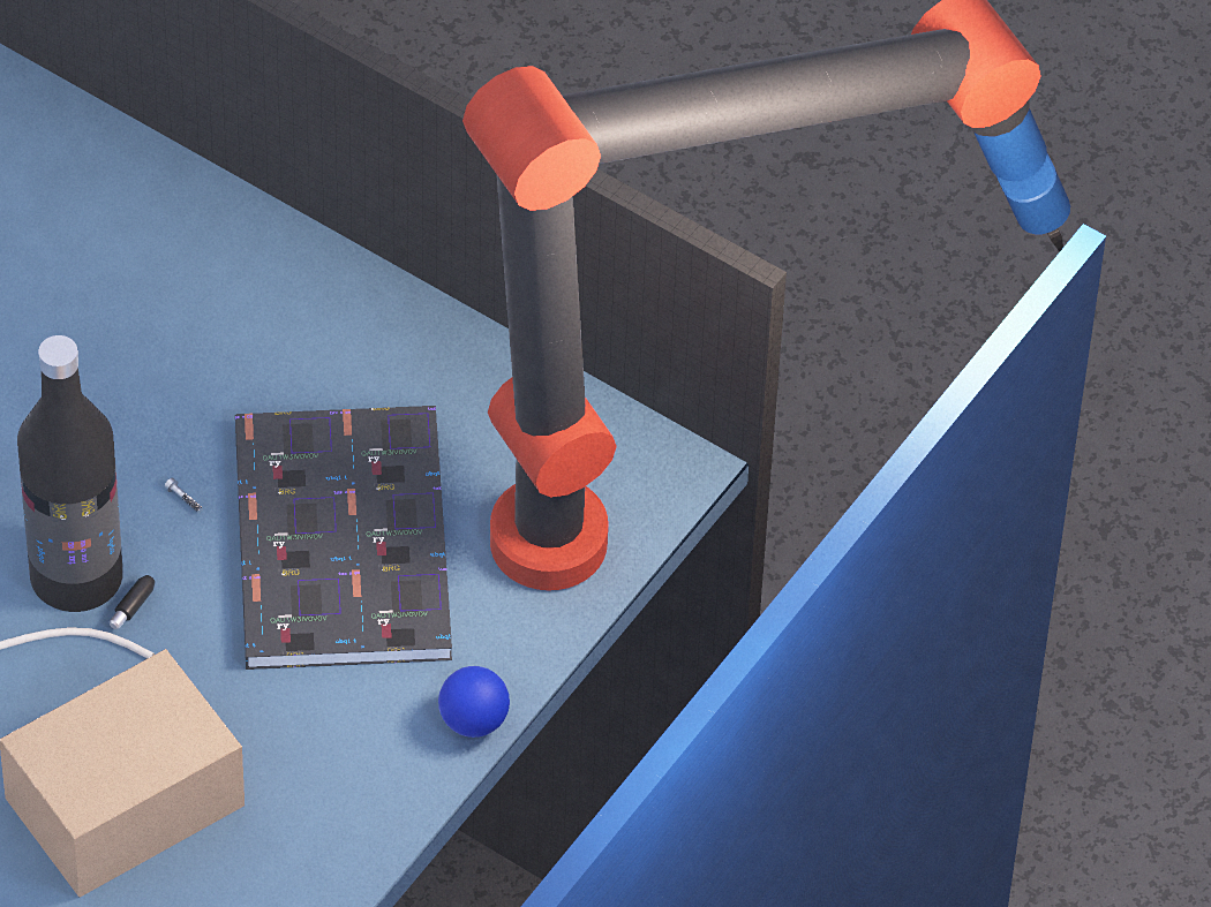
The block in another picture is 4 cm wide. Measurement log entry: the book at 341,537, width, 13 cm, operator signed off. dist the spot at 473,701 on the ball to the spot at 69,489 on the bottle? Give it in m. Roughly 0.28 m.
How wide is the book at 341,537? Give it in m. 0.13 m.
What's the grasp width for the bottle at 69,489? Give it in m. Roughly 0.06 m.
